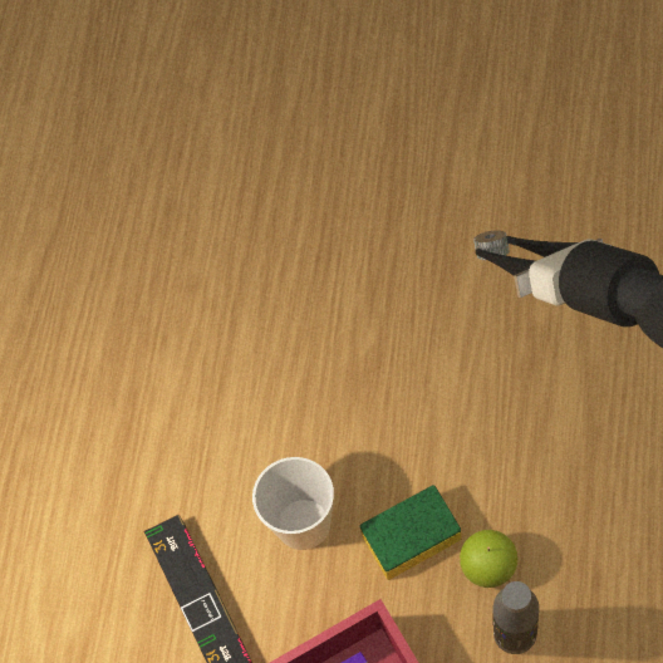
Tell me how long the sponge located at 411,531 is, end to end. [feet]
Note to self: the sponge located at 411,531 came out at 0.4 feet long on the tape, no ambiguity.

0.4 feet.

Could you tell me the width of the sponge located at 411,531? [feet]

About 0.3 feet.

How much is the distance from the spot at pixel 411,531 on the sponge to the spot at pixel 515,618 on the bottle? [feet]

About 0.8 feet.

